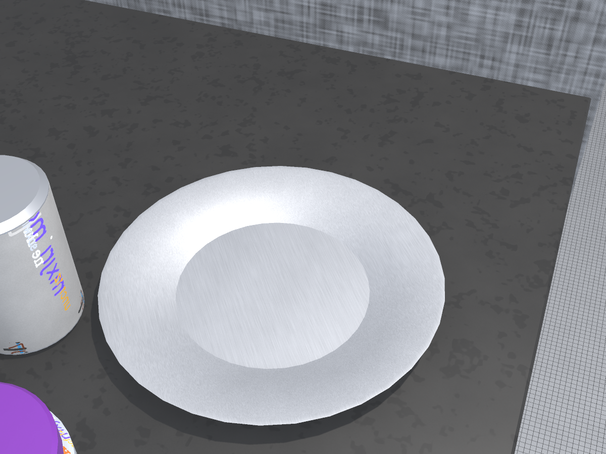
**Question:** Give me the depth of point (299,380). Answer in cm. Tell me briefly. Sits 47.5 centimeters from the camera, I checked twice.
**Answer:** In camera coordinates, point (299,380) has a depth of 47.5 centimeters.

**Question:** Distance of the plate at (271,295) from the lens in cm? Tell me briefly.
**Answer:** In camera coordinates, the plate at (271,295) has a depth of 53.1 centimeters.

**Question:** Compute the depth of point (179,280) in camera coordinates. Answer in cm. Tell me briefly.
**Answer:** The distance between the lens and point (179,280) is 54.2 centimeters.

